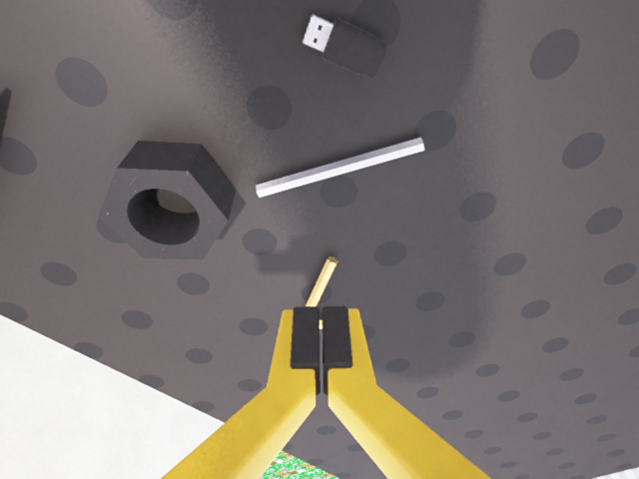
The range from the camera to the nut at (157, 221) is 14.6 centimeters.
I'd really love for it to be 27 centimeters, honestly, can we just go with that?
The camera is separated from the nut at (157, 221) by 14.6 centimeters.
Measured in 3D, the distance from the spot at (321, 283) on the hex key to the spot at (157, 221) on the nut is 7.7 centimeters.
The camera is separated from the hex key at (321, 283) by 17.9 centimeters.
